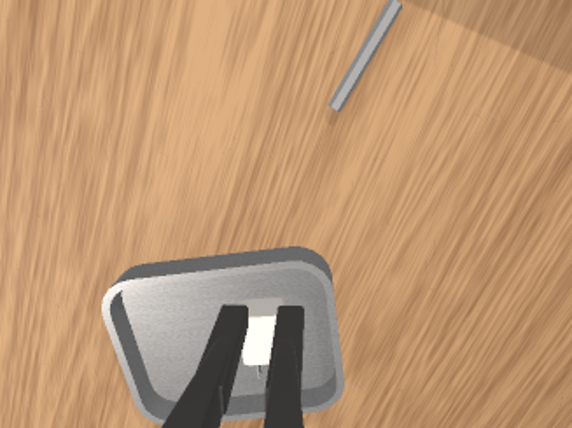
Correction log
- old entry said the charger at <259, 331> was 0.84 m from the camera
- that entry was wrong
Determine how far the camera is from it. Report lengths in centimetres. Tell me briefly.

23.7 cm.

